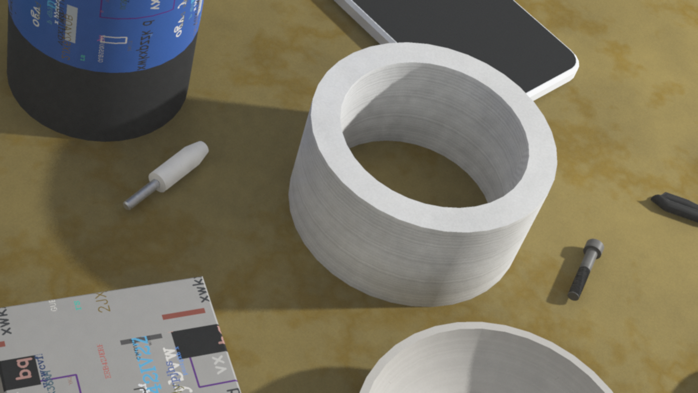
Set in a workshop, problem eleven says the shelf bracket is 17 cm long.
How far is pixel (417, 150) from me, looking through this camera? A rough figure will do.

56 cm

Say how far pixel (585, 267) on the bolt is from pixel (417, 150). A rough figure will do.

9 cm

